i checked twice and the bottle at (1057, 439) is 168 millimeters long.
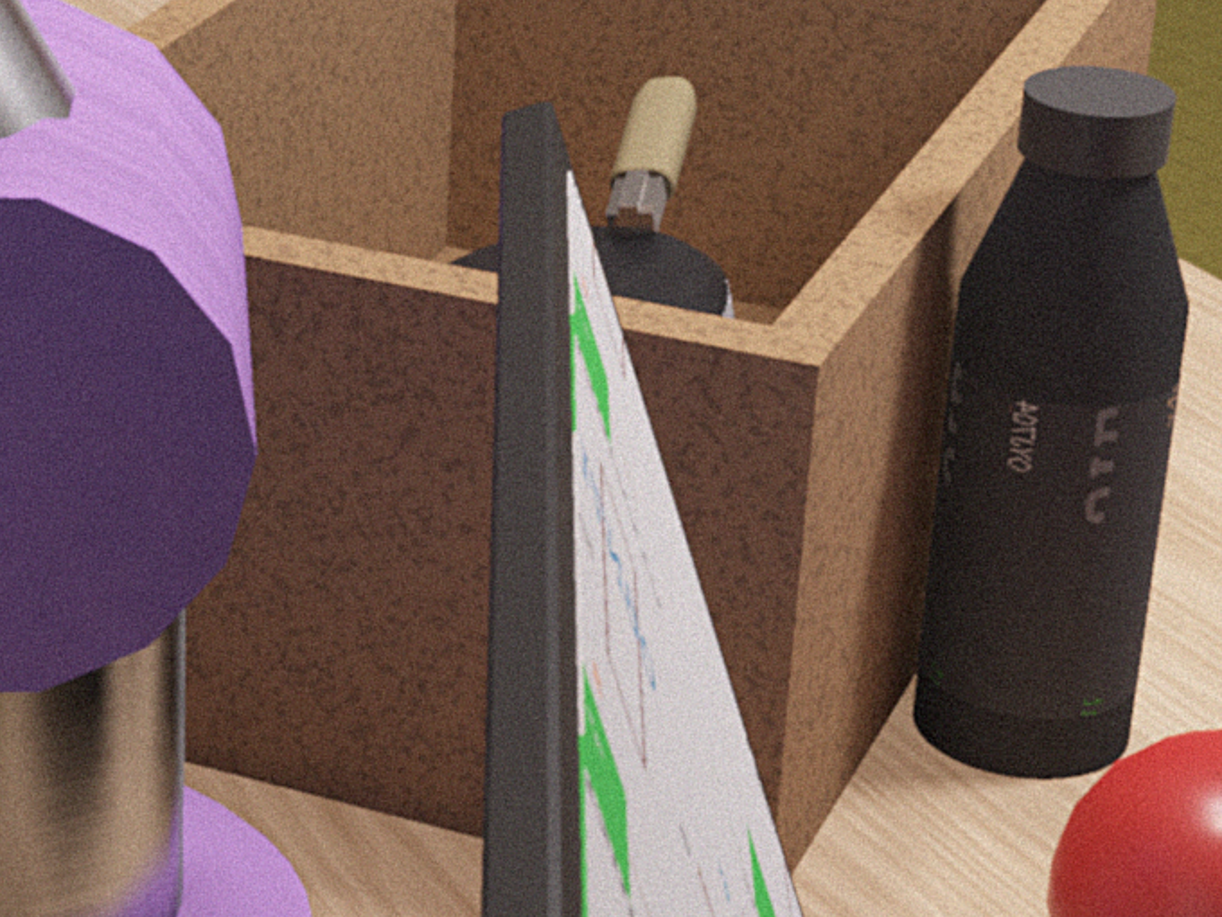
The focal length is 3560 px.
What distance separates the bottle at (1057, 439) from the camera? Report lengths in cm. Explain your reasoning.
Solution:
Physical size = 16.8 cm, as given
Edges: (1014, 777), (1103, 67)
Size in the image = √((1103 − 1014)² + (777 − 67)²) = 716 px
Depth = focal length × physical size ÷ size in the image = 3560 × 16.8 ÷ 716 = 83.5 cm
